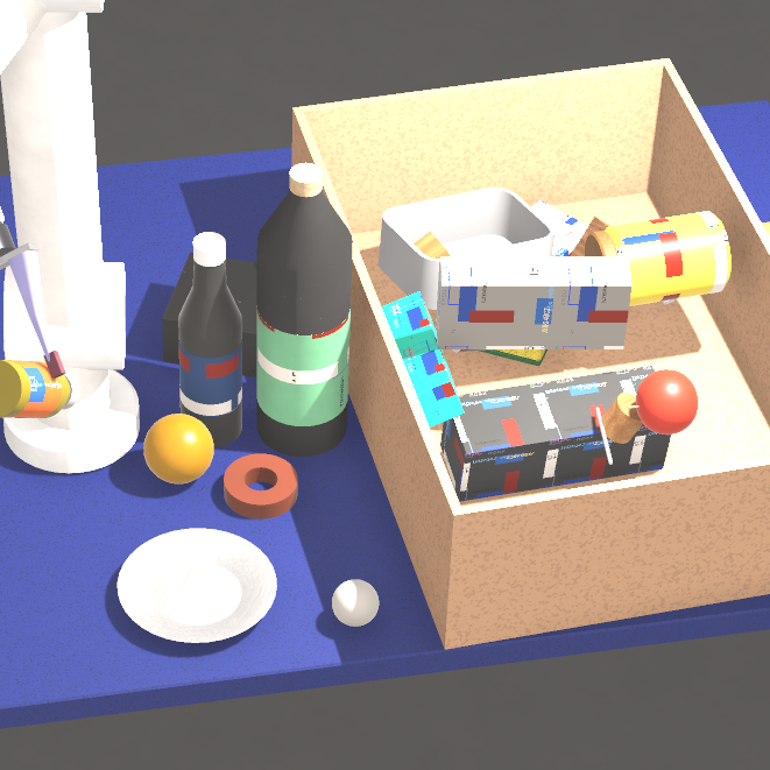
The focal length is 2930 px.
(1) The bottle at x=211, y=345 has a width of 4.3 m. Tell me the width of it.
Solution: 4.3 m can't be right. It looks like about 0.06 m.
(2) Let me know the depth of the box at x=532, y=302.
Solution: 2.72 m.
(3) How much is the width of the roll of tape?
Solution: 0.07 m.
